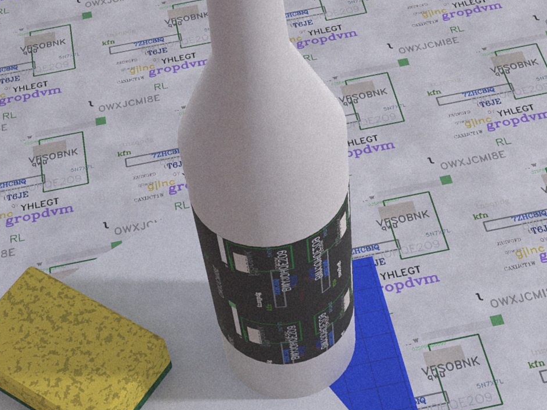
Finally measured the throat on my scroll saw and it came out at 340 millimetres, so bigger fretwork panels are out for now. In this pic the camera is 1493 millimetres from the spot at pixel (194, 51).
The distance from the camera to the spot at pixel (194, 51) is 1493 millimetres.
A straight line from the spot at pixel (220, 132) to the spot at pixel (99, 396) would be 177 millimetres long.
